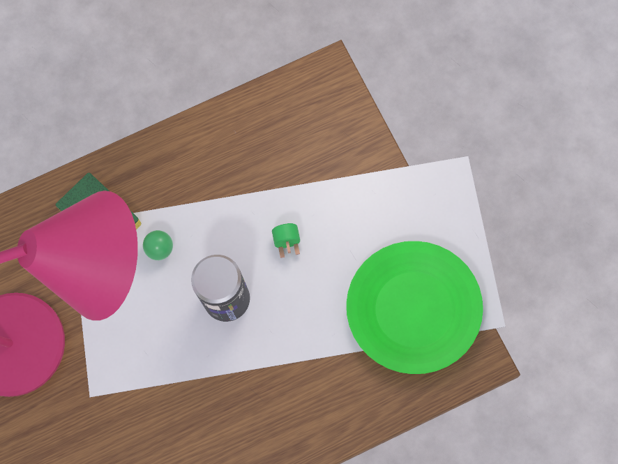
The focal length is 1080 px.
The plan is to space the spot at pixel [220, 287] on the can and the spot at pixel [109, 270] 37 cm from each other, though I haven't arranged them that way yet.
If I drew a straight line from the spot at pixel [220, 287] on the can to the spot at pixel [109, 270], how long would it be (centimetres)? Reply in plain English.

The distance from the spot at pixel [220, 287] on the can to the spot at pixel [109, 270] is 28.4 cm.

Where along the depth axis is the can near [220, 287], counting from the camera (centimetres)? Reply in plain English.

The can near [220, 287] has a depth from the camera of 140.3 cm.

